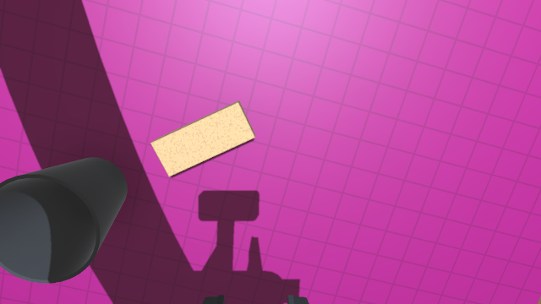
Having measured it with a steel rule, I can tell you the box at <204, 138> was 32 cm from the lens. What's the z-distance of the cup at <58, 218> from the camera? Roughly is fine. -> 32 cm
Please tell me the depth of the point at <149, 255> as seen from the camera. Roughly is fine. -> 36 cm
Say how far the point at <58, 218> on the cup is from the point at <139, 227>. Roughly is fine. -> 7 cm
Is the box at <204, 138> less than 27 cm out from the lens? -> nope
